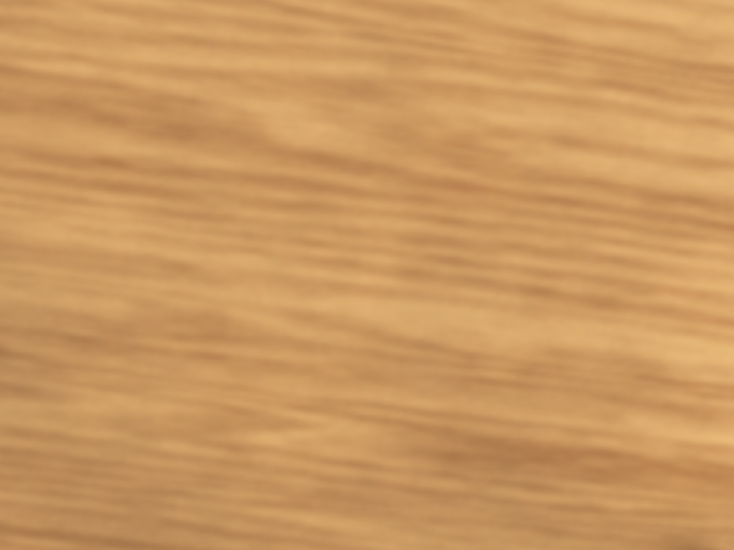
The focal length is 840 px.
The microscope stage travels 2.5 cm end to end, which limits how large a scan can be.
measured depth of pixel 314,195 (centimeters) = 14.4
